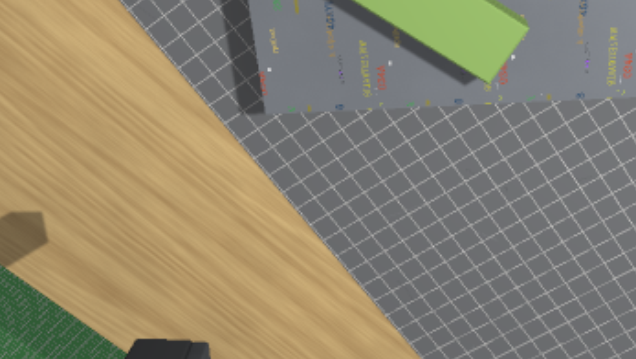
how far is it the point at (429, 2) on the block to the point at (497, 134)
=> ~9.1 cm.
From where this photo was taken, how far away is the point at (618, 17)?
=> ~32.9 cm.
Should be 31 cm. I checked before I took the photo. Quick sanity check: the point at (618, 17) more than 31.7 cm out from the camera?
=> No.
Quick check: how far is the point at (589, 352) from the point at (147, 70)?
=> ~26.1 cm.
